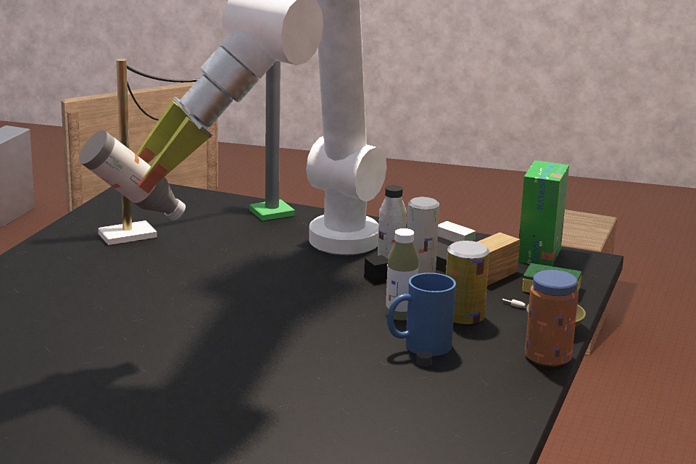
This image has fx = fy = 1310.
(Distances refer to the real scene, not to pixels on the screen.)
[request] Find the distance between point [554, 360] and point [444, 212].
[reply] The Euclidean distance from point [554, 360] to point [444, 212] measures 3.02 m.
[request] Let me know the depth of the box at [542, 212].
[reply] In camera coordinates, the box at [542, 212] has a depth of 2.27 m.
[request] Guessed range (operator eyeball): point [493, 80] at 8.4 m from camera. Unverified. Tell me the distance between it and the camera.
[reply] Measured from the camera, point [493, 80] is 5.3 m away.
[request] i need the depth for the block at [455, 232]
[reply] The distance from the camera to the block at [455, 232] is 2.39 m.
